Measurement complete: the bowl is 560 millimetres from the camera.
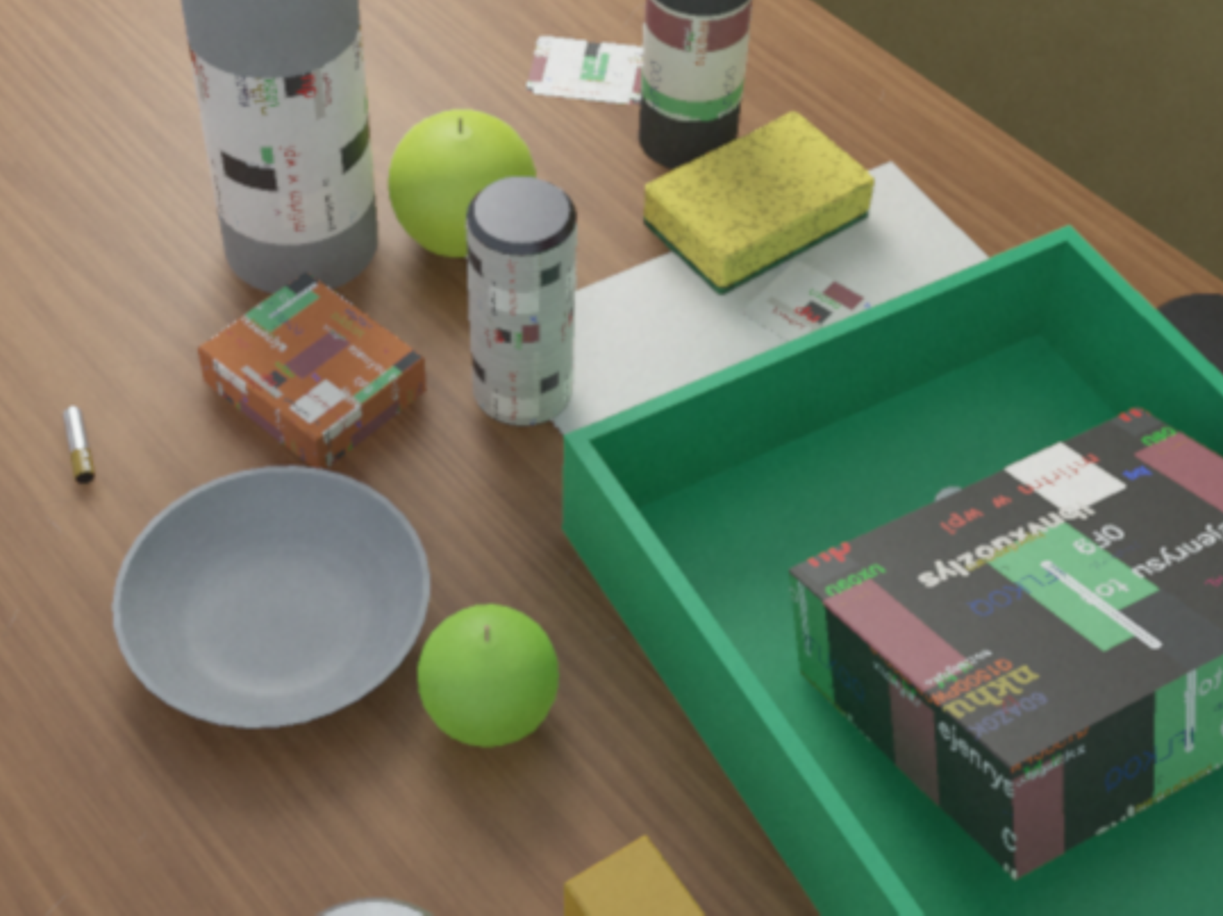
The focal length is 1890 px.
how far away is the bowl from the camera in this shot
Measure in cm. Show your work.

Distance from the camera ≈ 56.0 cm (given)
There's nothing to calculate: the depth is 56.0 cm.
